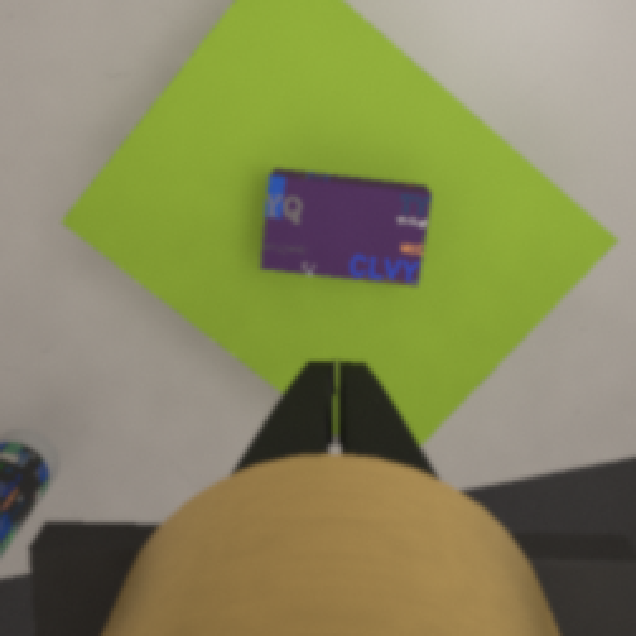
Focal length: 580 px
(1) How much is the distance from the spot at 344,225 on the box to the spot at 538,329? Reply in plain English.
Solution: About 7.7 inches.
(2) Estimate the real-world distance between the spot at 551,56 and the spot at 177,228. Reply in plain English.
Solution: The distance is about 10.1 inches.
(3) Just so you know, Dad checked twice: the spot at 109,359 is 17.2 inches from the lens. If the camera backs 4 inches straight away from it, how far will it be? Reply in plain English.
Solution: That would be 21.2 inches.
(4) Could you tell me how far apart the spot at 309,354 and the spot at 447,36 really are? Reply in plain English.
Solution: Straight line: 8.5 inches.
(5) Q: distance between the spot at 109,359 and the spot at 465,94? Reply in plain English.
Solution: 12.2 inches
